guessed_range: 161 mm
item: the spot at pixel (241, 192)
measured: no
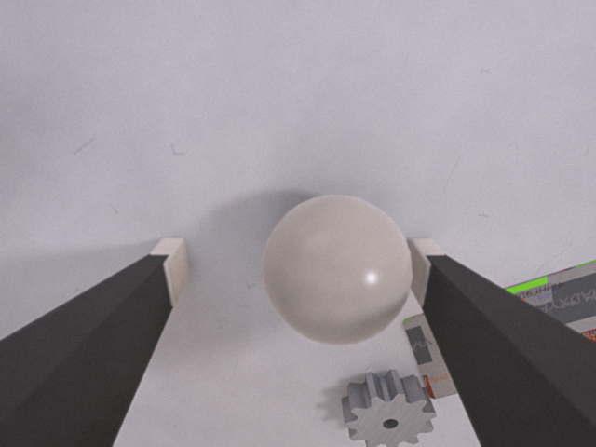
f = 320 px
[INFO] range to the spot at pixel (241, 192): 107 mm
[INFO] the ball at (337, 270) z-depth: 74 mm
